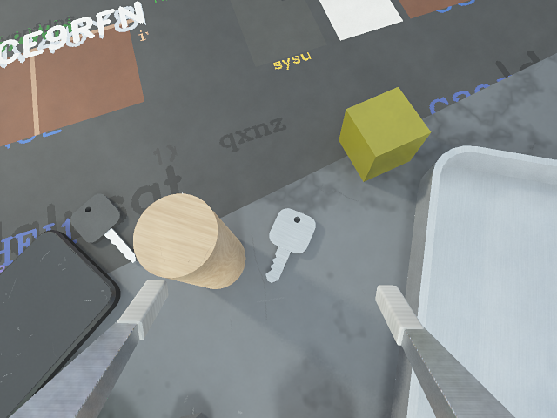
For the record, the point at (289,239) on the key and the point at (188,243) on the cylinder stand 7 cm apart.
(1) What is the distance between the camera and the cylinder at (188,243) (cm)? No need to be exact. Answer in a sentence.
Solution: The camera is 11 cm from the cylinder at (188,243).
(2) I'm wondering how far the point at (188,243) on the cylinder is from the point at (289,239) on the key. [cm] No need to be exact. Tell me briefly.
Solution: According to the information above, 7 cm.
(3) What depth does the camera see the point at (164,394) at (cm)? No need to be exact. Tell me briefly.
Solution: Depth: 15 cm.
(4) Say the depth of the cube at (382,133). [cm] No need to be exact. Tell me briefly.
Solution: 16 cm from the camera.
